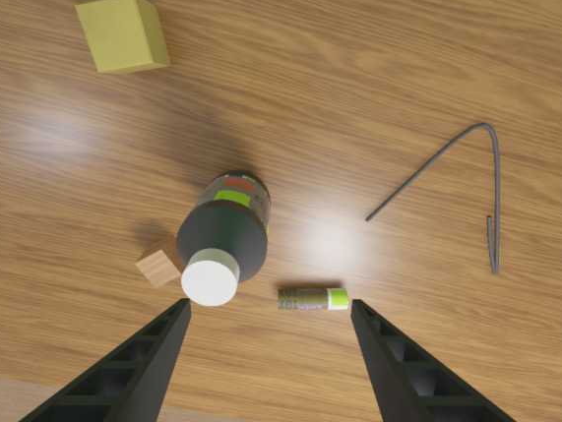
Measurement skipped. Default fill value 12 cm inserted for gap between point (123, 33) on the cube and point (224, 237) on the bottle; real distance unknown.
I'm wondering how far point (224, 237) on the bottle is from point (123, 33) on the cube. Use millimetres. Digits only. 147
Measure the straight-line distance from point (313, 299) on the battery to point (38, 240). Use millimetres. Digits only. 279
